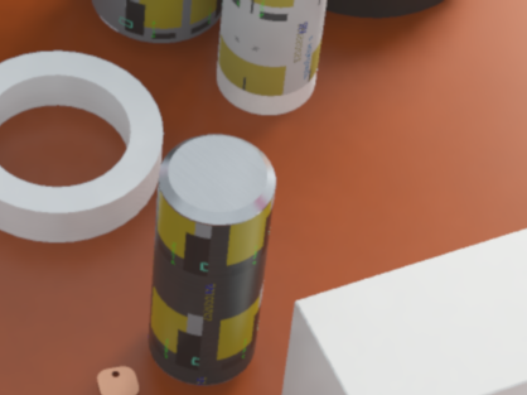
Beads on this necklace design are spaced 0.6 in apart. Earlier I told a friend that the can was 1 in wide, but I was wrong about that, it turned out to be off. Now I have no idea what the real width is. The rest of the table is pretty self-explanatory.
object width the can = 2 in.
